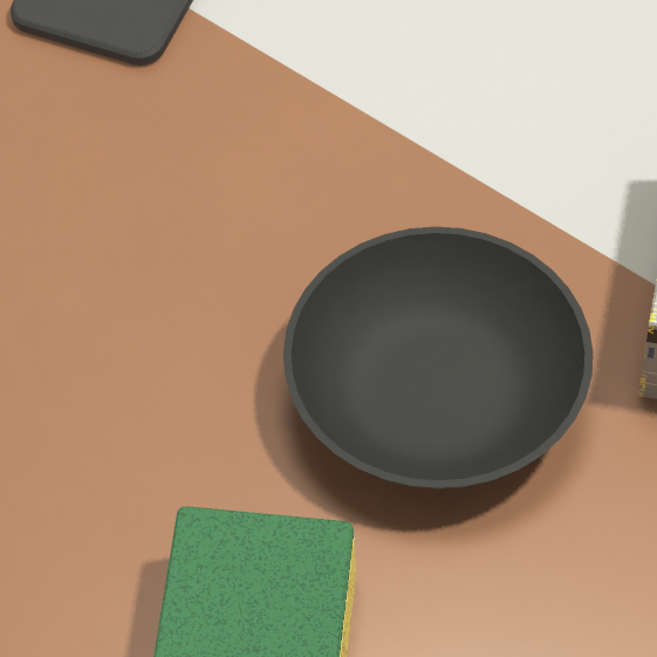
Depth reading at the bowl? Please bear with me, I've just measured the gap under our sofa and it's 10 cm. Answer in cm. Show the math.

Actual size ~ 11.2 cm
Opposite edges: (283, 348), (592, 367)
Size in the image = sqrt((592 - 283)**2 + (367 - 348)**2) = 310 px
Focal length ~ 2310 px
Depth = focal length * actual size / size in the image = 2310 * 11.2 / 310 = 83.5 cm
